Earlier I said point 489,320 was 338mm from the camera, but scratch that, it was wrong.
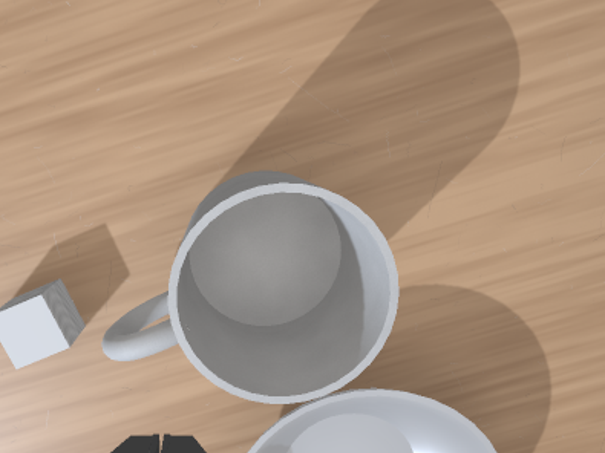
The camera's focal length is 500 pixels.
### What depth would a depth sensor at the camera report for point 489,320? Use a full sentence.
The distance from the camera to point 489,320 is 267mm.

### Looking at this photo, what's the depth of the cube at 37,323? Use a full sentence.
The depth of the cube at 37,323 is 203mm.

